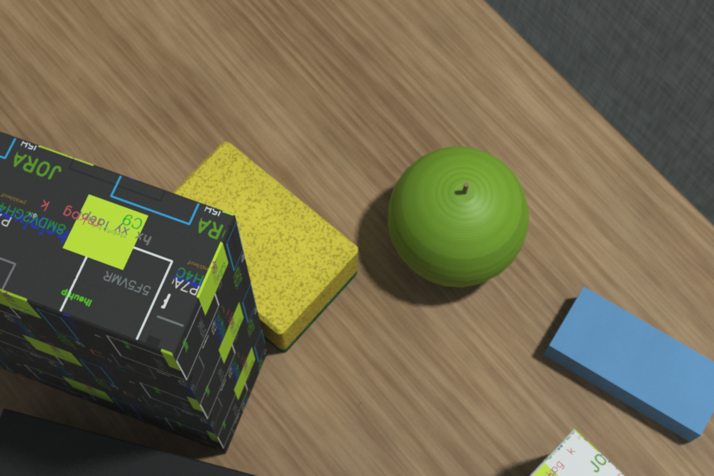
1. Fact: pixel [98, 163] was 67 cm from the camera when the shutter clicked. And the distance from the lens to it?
67 cm
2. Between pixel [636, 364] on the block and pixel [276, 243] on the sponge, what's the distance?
approx. 20 cm
